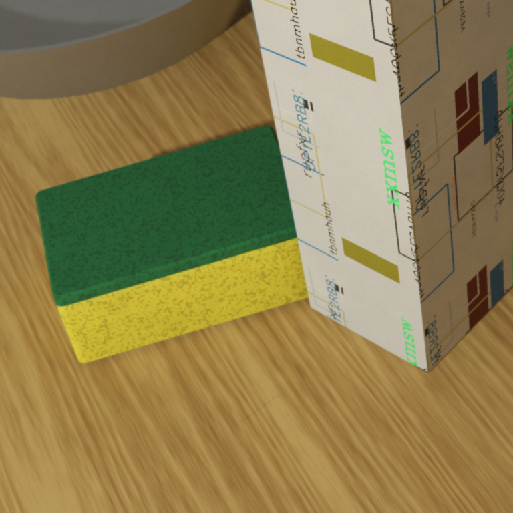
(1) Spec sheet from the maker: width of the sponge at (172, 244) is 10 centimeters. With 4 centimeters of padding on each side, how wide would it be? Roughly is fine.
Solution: 18 centimeters
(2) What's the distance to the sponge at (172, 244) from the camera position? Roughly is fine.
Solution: approximately 49 centimeters
